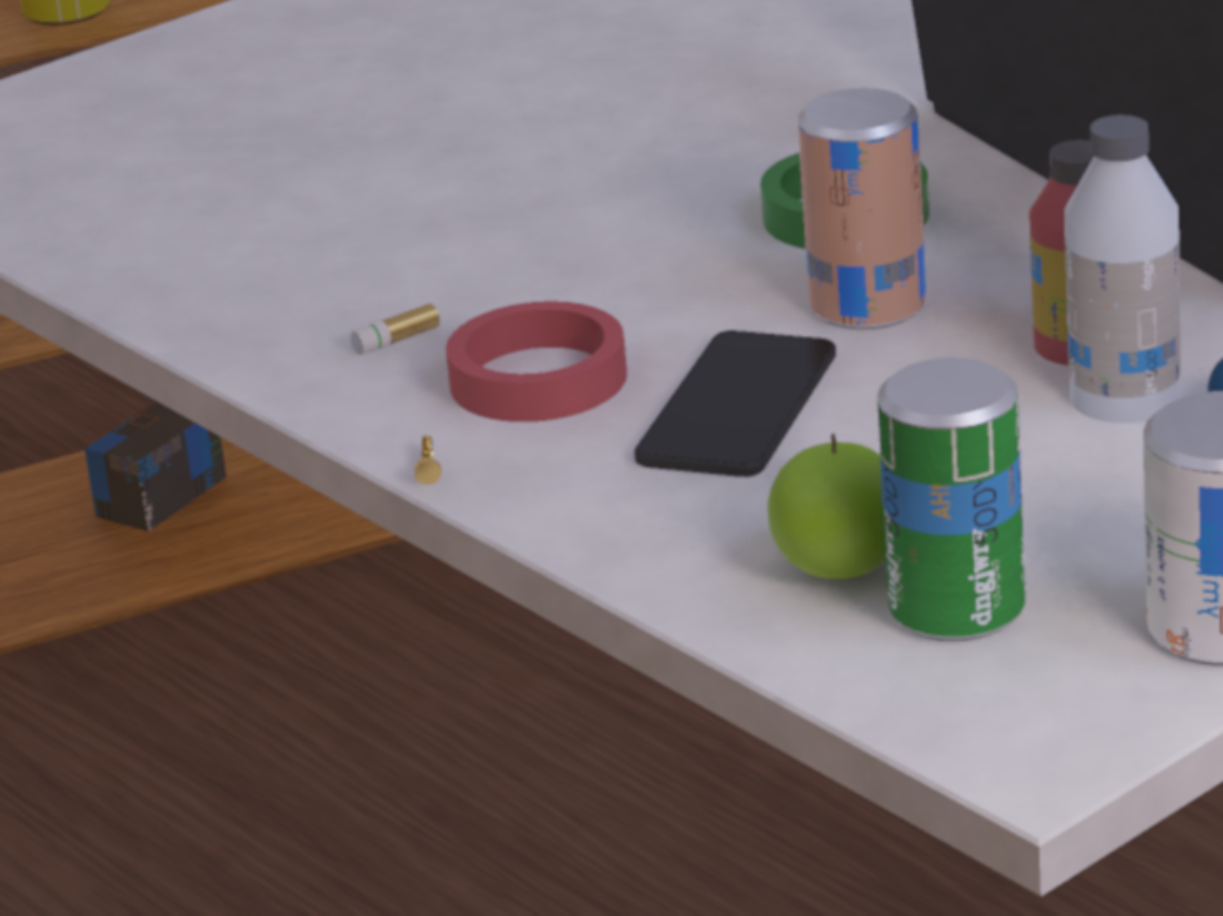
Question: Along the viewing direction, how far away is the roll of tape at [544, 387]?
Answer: Approximately 6.4 feet.

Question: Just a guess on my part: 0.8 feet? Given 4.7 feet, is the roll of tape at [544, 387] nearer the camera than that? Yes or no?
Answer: no

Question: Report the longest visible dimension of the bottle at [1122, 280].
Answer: It measures roughly 0.5 feet.

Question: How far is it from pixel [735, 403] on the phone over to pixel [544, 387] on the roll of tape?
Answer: The distance is about 0.3 feet.

